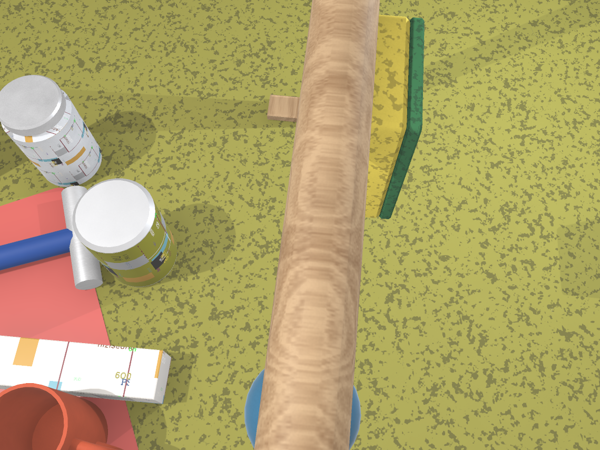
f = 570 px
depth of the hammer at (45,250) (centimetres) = 59.7
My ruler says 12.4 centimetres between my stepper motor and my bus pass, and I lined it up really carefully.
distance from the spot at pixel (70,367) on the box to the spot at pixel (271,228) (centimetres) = 24.1
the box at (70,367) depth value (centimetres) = 53.3
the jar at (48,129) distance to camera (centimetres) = 55.3
